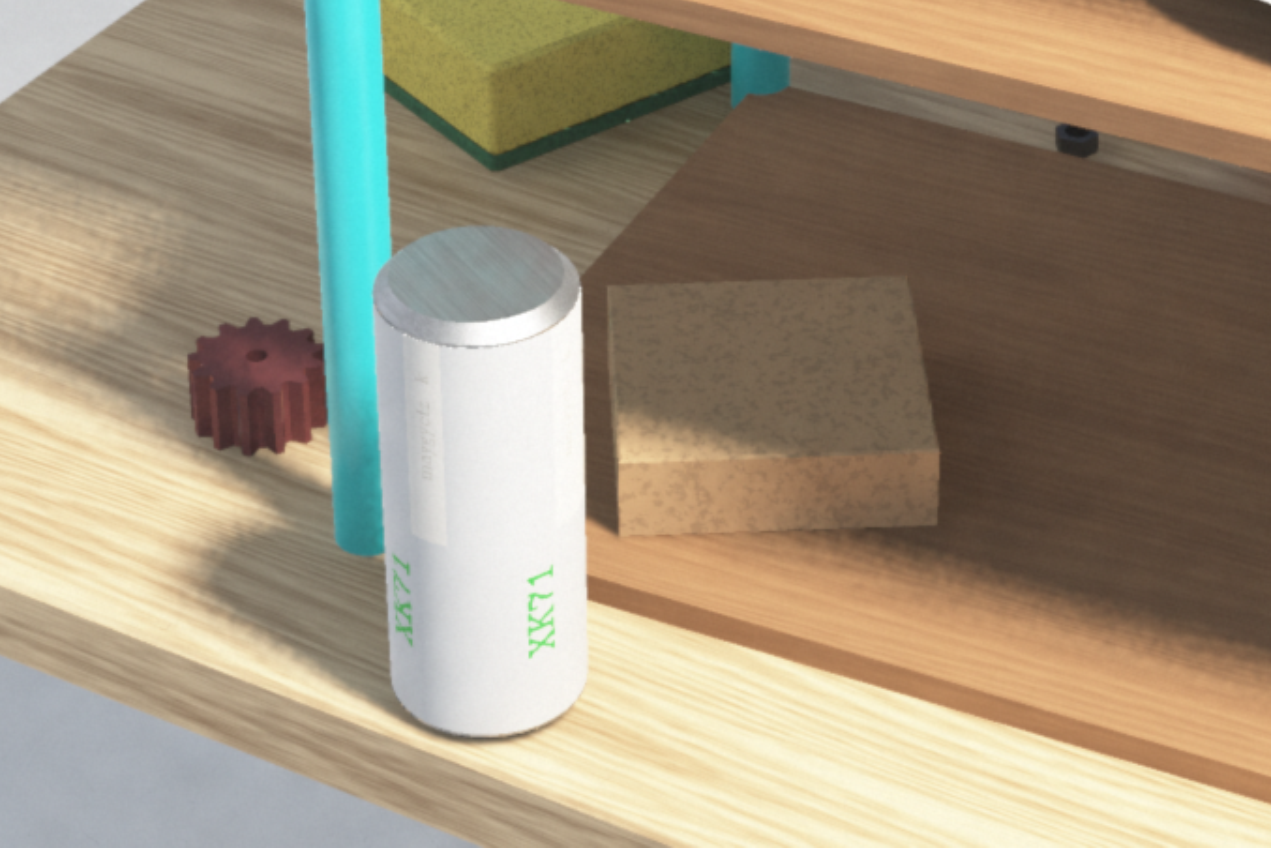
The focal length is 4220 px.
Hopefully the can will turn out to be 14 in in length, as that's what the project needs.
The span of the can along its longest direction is 5 in.
